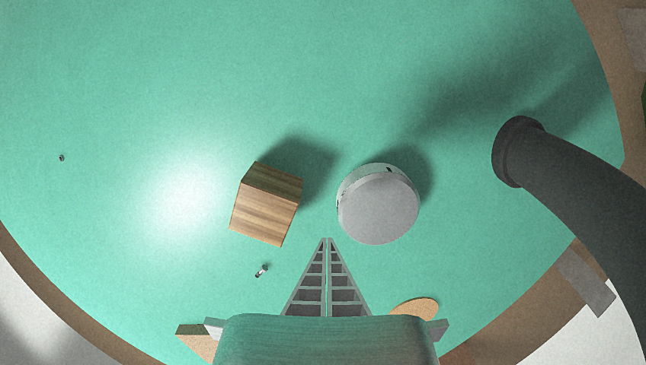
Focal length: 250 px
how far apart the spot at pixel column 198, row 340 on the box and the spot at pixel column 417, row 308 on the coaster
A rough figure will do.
Estimated: 39 cm.
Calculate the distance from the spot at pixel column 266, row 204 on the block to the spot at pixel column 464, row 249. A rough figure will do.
Estimated: 28 cm.
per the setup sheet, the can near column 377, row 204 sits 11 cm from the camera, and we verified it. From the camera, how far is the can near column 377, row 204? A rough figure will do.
11 cm from the camera.
